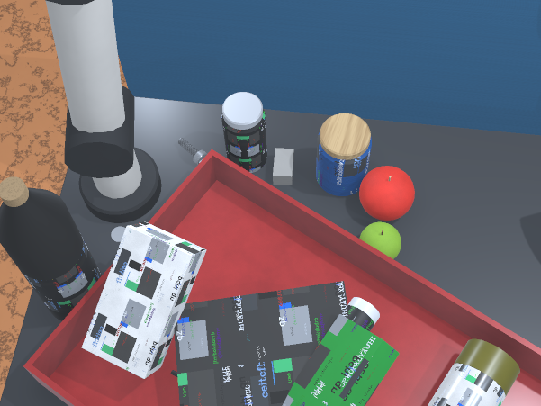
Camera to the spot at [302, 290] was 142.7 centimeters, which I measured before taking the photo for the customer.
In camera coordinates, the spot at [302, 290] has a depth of 142.7 centimeters.
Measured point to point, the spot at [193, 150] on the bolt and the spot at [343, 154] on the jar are 33.9 centimeters apart.
